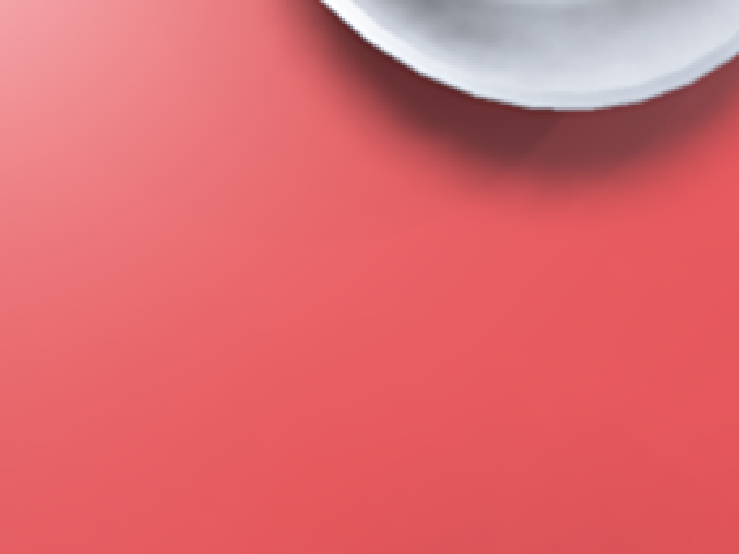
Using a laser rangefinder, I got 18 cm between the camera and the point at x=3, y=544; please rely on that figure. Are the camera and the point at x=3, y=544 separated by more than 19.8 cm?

No

